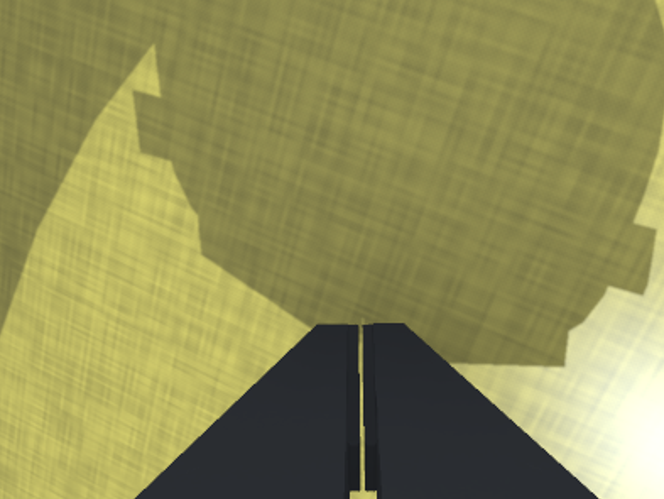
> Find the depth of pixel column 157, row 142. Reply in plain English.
The depth of pixel column 157, row 142 is 142 millimeters.
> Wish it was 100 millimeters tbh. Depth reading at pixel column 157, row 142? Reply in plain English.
Pixel column 157, row 142 is at a depth of 142 millimeters.
